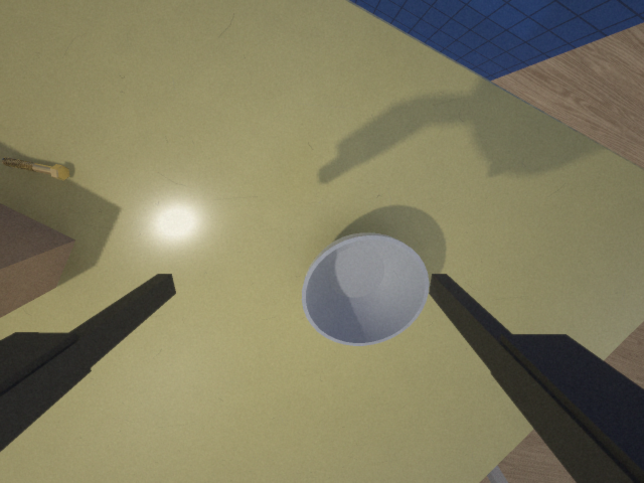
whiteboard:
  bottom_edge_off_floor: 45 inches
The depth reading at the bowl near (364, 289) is 8.6 inches.
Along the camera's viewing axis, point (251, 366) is 9.7 inches out.
